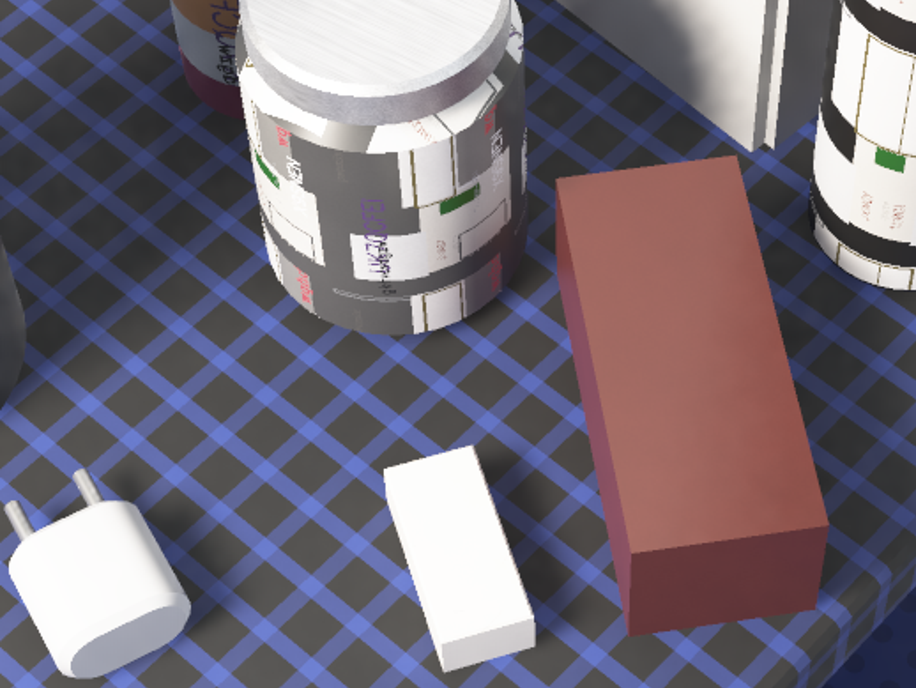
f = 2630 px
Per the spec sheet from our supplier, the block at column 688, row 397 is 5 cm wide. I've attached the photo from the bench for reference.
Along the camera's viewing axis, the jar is 58 cm out.
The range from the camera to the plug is 59 cm.
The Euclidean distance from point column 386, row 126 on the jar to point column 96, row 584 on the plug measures 12 cm.
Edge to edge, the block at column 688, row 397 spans 5 cm.
